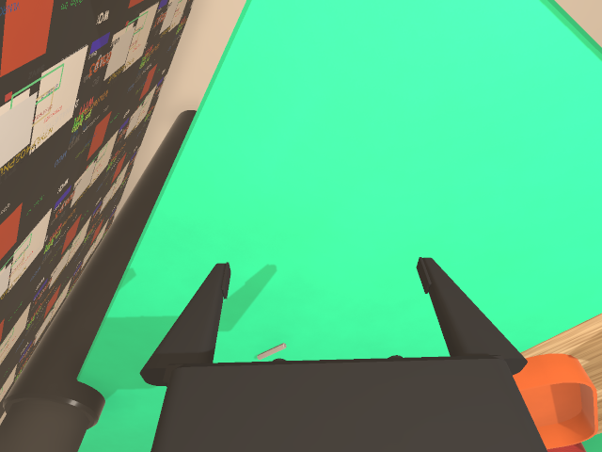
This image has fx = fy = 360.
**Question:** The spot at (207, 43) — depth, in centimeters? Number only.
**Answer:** 75.9

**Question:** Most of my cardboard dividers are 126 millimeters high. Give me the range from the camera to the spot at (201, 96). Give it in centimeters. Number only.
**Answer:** 83.1

